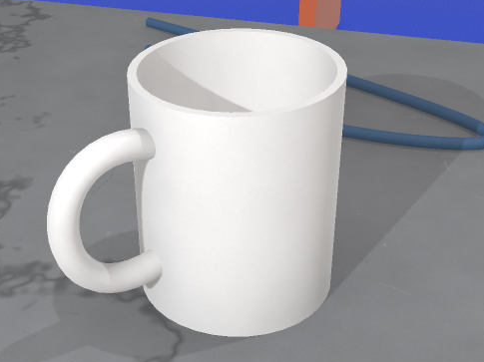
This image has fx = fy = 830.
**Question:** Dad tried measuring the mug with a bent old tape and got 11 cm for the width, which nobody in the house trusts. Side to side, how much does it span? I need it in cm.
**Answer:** around 8.9 cm

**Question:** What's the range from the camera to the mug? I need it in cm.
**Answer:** around 25 cm

